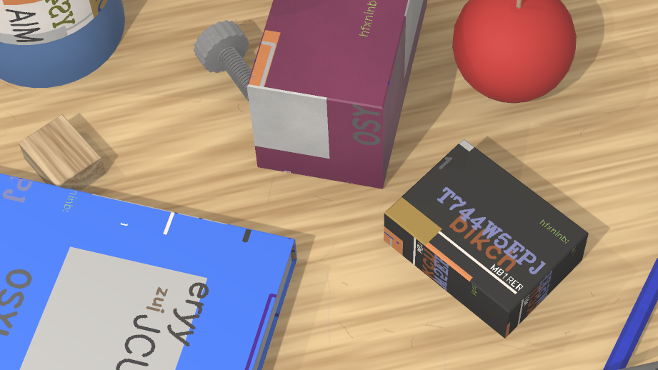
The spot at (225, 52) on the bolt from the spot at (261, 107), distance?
3.1 inches
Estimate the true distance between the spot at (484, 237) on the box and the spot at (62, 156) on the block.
9 inches
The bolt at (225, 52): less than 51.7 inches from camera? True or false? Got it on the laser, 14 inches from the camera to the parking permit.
true
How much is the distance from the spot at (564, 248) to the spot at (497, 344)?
2.3 inches
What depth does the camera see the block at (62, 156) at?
31 inches
